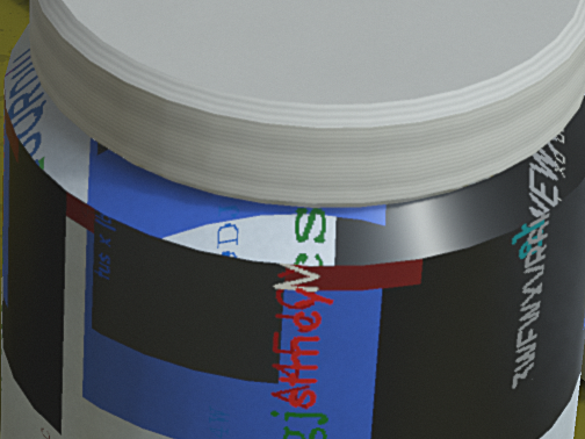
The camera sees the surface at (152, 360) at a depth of 0.499 meters.
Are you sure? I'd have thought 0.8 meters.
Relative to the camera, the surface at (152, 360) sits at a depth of 0.499 meters.
